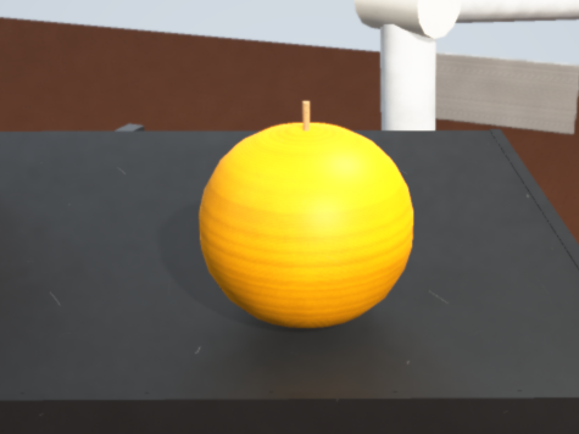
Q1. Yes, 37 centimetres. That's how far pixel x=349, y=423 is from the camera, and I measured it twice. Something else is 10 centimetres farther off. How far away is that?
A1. 47 centimetres.

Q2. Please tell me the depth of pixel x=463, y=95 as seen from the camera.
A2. 475 centimetres.

